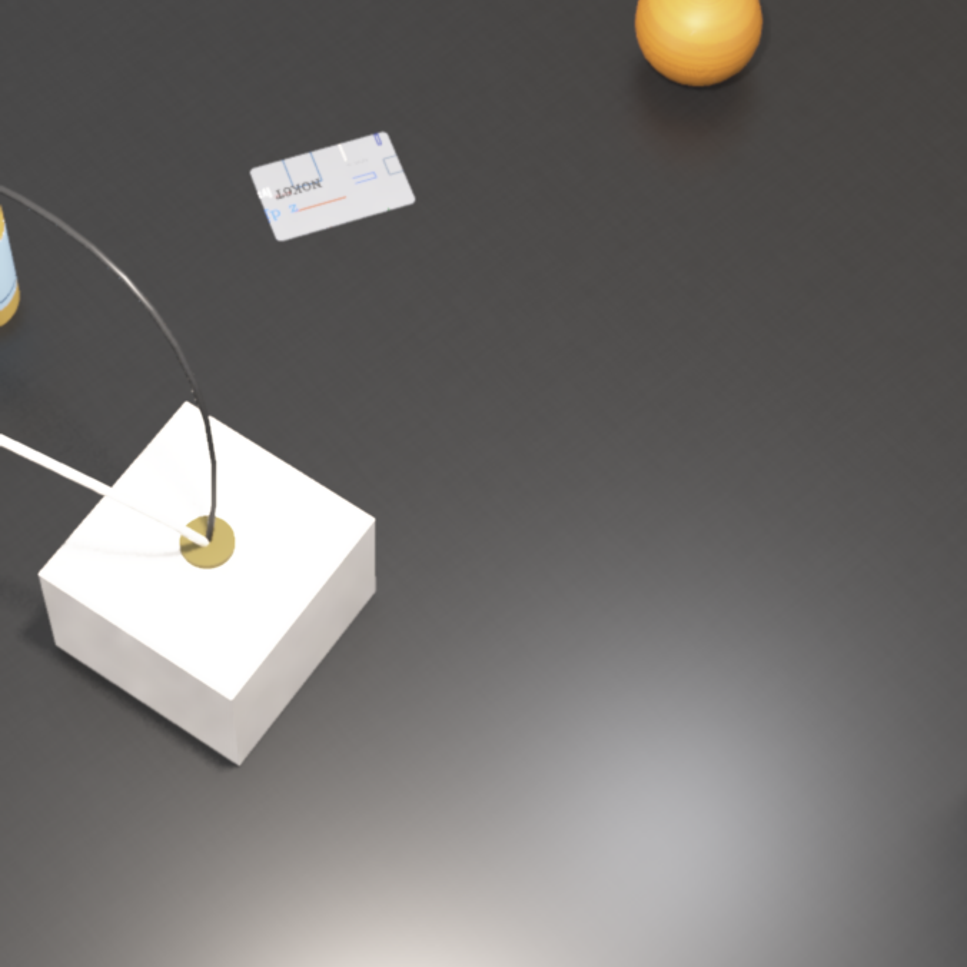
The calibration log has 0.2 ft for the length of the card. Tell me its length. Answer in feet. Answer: 0.2 ft
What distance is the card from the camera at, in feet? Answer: Approximately 3.8 ft
